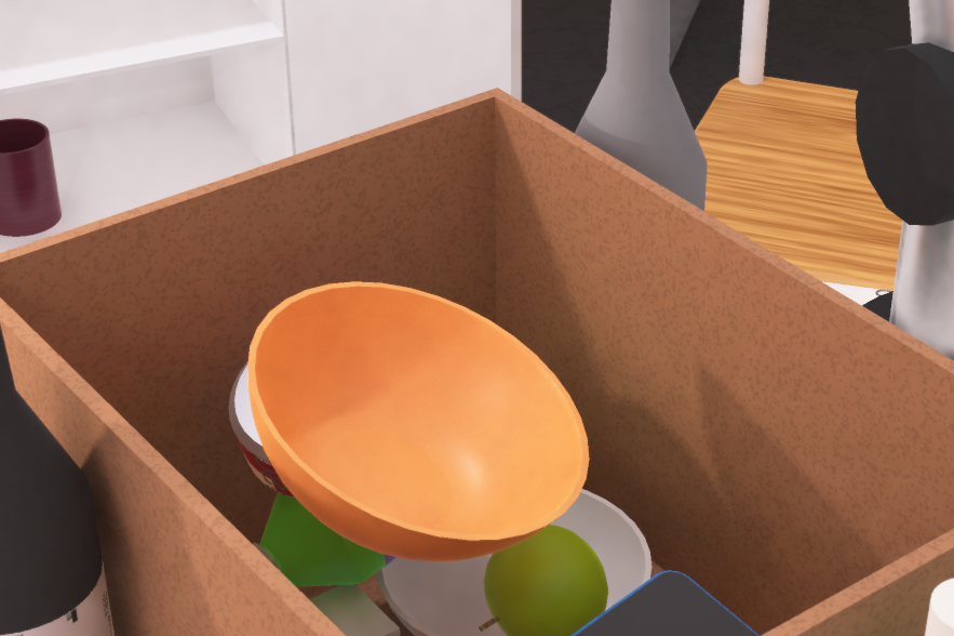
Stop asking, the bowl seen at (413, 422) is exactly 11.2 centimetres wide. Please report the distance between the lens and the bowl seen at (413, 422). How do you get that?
Physical size = 11.2 cm (your figure)
Edge pixels: (251, 345), (570, 505)
Size in pixels = sqrt((570 - 251)^2 + (505 - 345)^2) = 357 px
Focal length ≈ 1960 px
Distance = focal length * physical size / size in pixels = 1960 * 11.2 / 357 = 61.5 cm
